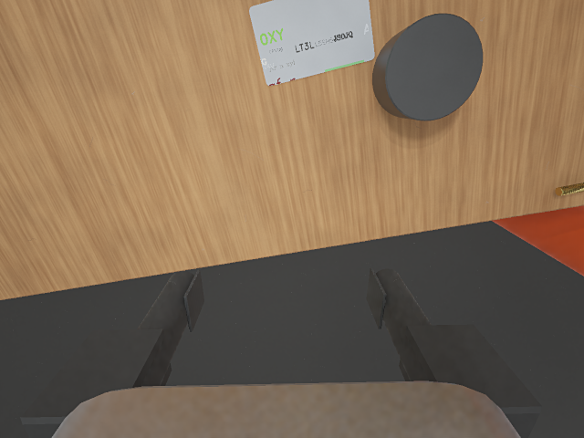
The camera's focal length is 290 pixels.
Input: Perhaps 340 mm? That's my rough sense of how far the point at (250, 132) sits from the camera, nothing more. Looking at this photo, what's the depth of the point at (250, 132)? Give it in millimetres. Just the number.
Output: 245
